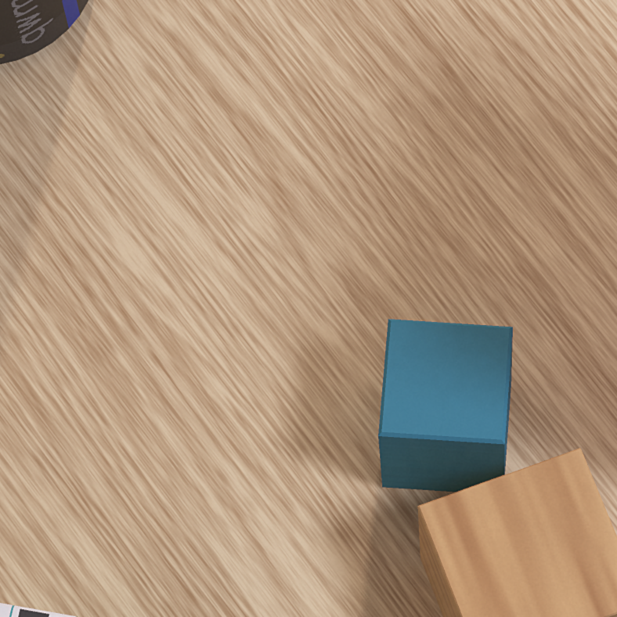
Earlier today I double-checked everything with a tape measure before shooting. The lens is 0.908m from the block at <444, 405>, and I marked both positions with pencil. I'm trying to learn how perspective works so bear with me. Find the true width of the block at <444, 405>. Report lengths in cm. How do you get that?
Depth ≈ 90.8 cm (your figure)
Edge pixels: (381, 402), (509, 411)
Size in pixels = √((509 - 381)² + (411 - 402)²) = 128 px
Focal length ≈ 3360 px
Actual size = depth · size in pixels / focal length = 90.8 · 128 / 3360 = 3.5 cm
